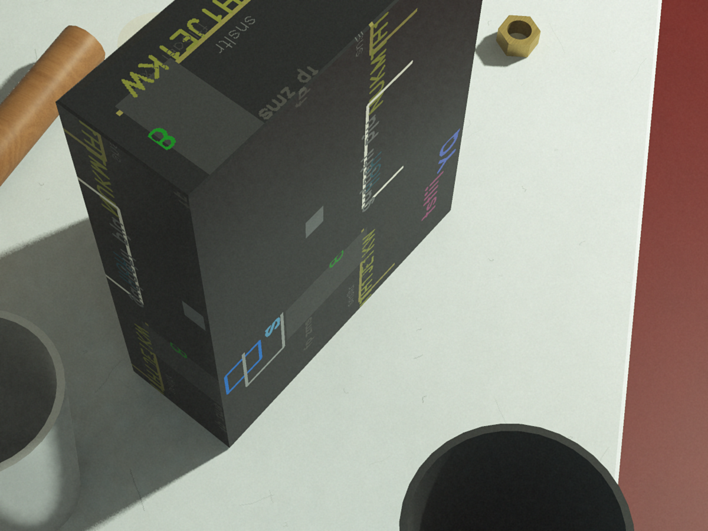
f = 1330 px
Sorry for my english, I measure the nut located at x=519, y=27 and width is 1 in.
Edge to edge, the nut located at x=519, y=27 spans 1 in.
